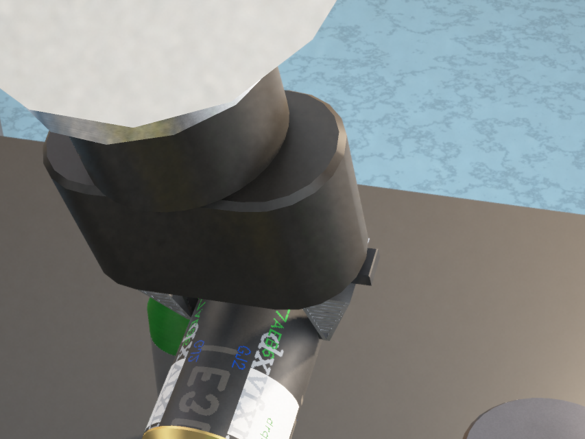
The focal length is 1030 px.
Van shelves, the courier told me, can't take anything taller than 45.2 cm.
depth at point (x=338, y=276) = 34.5 cm
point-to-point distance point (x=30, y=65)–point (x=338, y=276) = 15.9 cm
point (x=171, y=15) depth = 22.1 cm
